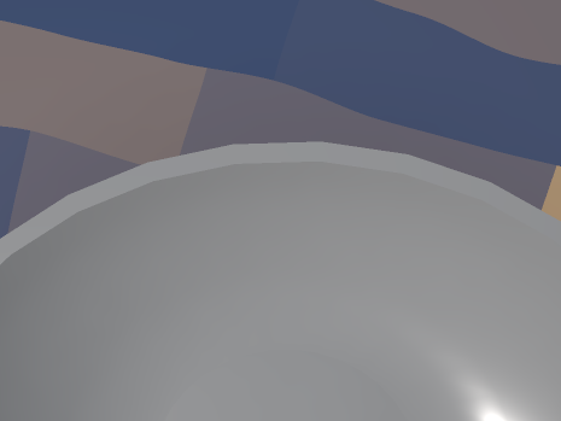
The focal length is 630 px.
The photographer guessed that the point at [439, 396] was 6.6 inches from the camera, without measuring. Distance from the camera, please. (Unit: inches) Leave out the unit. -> 5.6
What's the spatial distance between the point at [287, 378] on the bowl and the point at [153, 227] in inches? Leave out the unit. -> 2
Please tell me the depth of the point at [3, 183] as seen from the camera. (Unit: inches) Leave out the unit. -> 5.5
